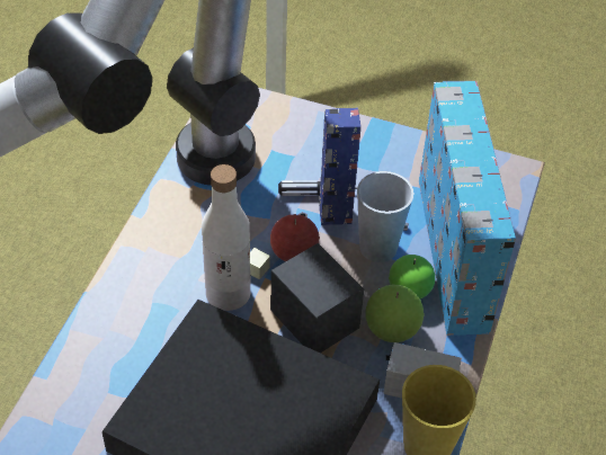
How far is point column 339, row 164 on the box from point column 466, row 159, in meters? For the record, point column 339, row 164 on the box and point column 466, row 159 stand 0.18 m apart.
0.18
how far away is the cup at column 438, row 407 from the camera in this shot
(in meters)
1.34
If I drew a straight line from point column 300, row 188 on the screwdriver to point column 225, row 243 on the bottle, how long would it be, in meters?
0.26
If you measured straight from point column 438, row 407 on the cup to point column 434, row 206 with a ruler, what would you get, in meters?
0.3
